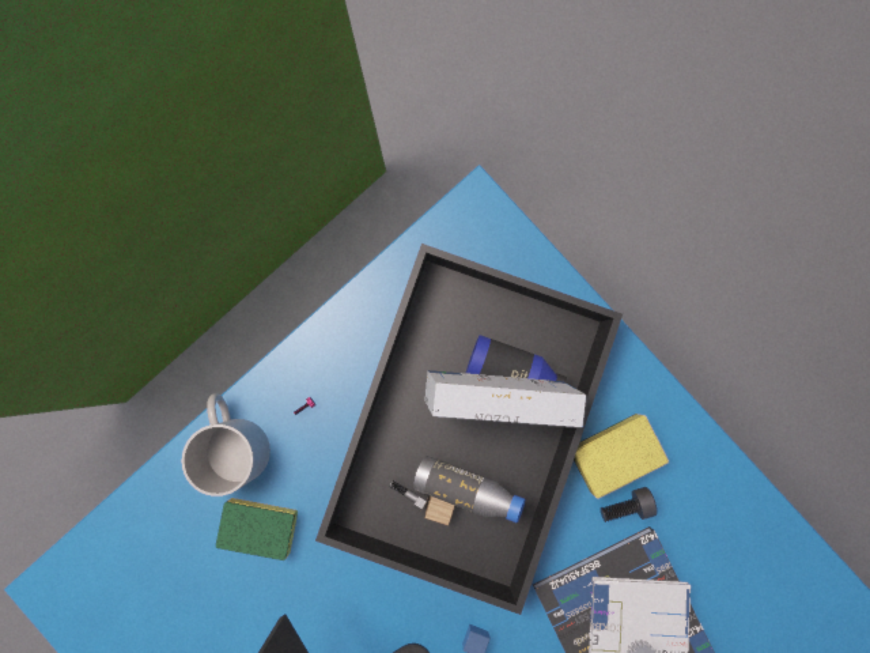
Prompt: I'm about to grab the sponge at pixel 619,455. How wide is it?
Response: 7.2 centimetres

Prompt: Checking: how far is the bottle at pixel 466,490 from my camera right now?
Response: 85 centimetres

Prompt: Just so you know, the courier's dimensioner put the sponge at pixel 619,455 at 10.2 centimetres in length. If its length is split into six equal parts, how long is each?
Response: 1.7 centimetres

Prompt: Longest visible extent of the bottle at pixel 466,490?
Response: 12.9 centimetres

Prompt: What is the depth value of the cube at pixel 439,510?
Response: 85.4 centimetres

